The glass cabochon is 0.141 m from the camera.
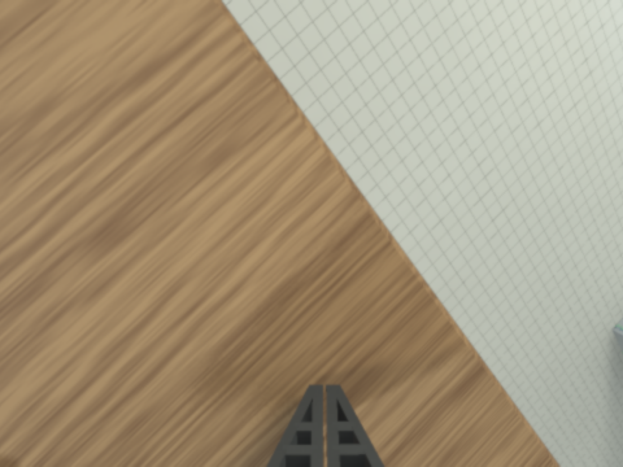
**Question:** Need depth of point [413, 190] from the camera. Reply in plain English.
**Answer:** It's roughly 1.118 m from the lens.

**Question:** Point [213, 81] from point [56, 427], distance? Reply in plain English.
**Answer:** Estimated: 0.082 m.

